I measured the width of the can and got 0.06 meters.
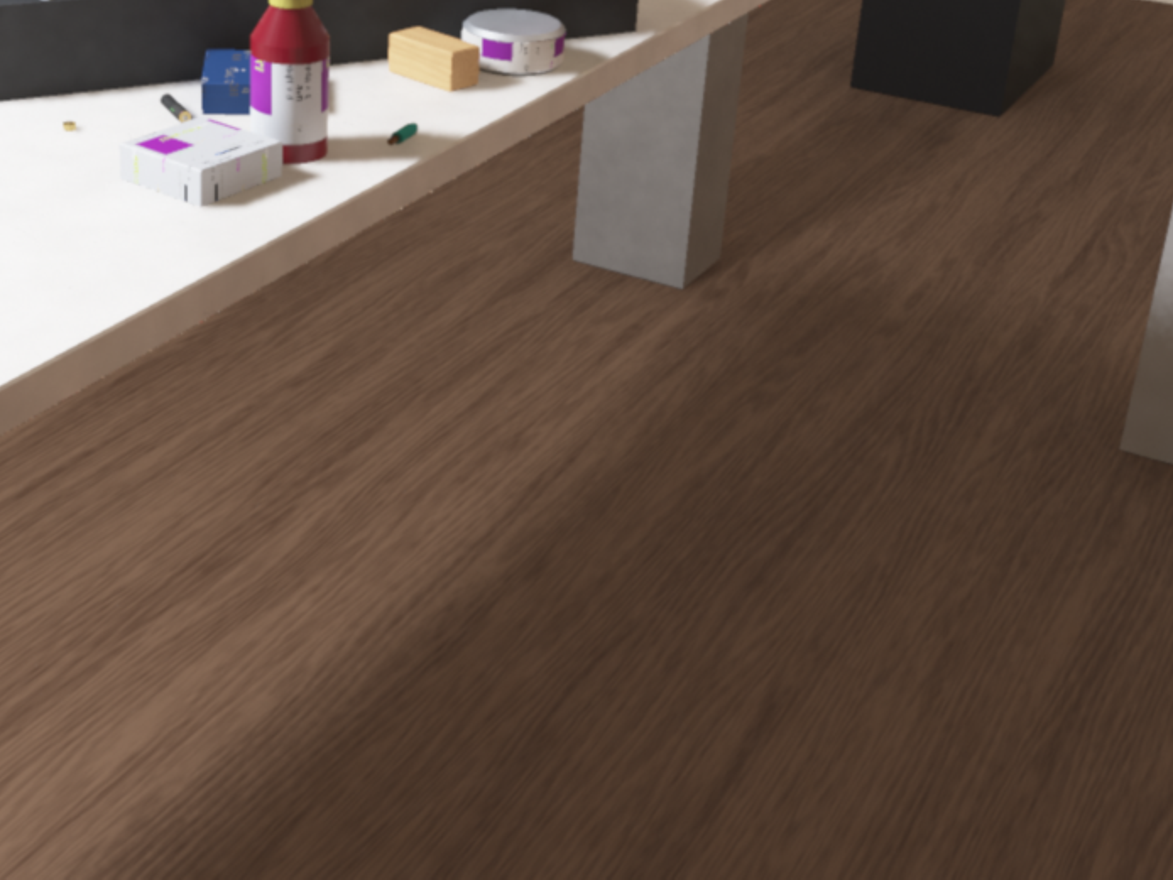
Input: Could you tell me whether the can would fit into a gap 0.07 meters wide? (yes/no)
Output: Yes
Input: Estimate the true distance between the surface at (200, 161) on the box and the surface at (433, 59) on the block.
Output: 0.24 meters
